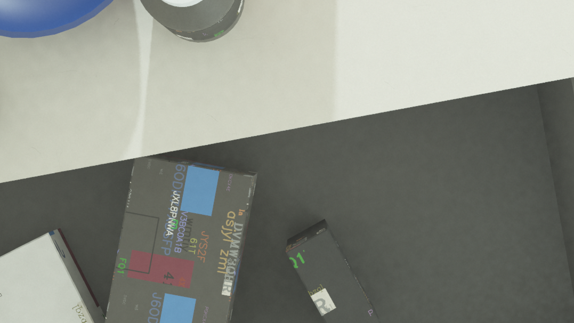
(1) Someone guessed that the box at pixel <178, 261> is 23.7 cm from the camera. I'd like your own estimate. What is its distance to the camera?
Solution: 67.5 cm.
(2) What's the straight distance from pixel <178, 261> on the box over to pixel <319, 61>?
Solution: 15.5 cm.
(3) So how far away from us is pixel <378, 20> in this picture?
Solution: 60.1 cm.
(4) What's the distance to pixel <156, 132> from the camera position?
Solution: 60.3 cm.
